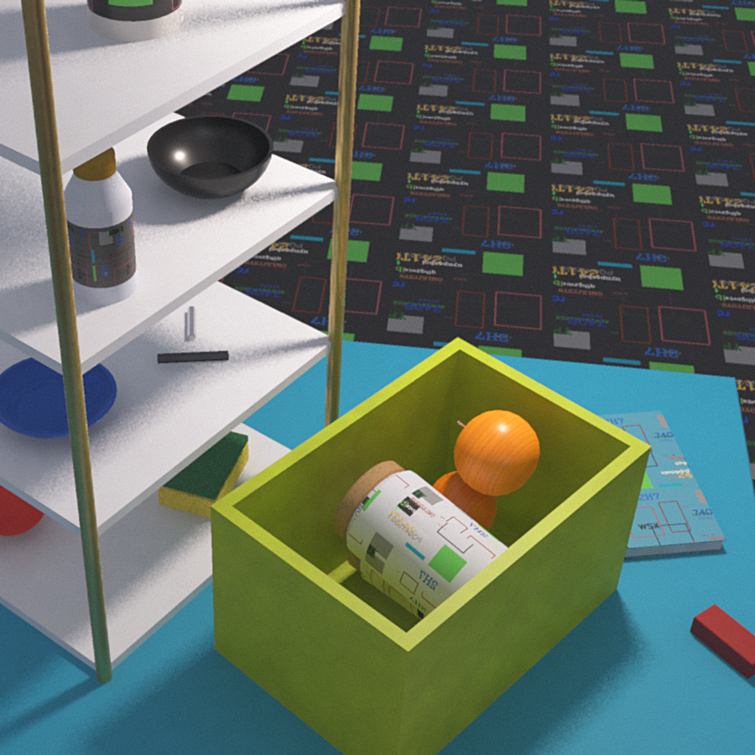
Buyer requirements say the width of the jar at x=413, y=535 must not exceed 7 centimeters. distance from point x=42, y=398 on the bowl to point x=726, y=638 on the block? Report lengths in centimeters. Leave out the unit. 60.5
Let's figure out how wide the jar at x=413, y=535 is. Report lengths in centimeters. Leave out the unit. 8.1
